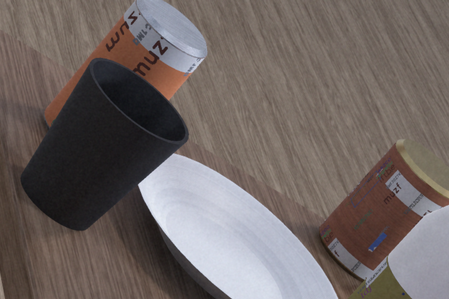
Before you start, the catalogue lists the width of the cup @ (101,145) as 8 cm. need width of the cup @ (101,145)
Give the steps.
Actual span = 8.0 cm (as stated)
So the width is 8.0 cm.
